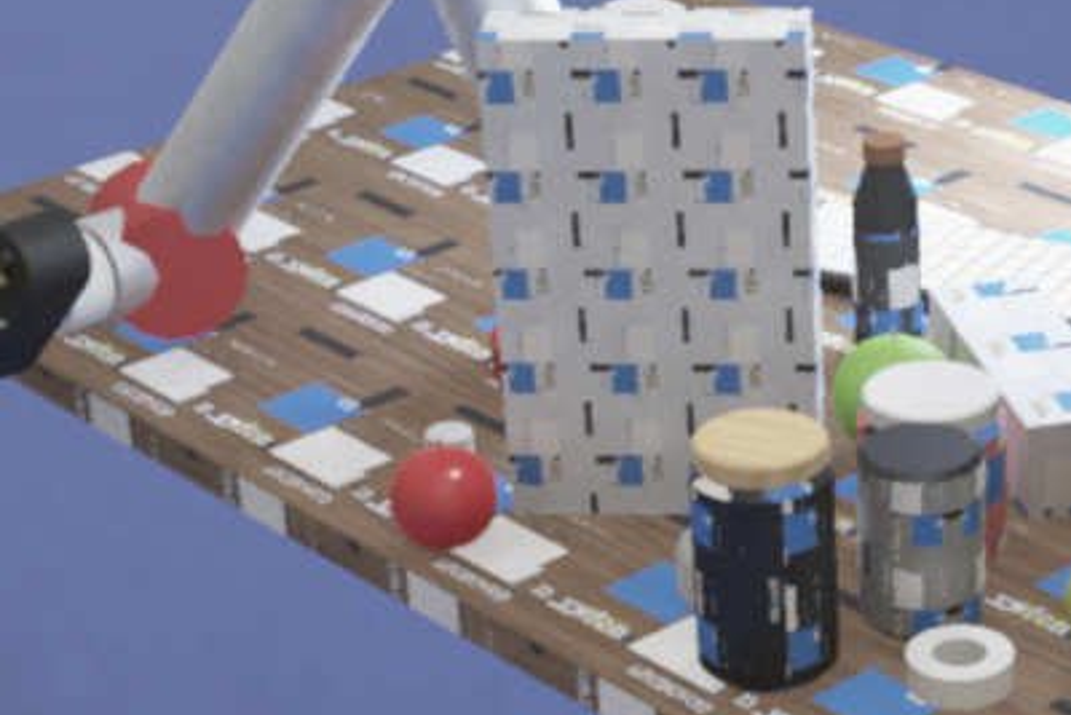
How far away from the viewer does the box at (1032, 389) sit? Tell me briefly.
Roughly 1.98 meters from the viewpoint.
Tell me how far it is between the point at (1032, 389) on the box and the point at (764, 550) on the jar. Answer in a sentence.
They're about 0.3 meters apart.
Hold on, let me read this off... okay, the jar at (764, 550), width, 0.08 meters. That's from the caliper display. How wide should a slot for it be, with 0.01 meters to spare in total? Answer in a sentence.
That comes to 0.09 meters.
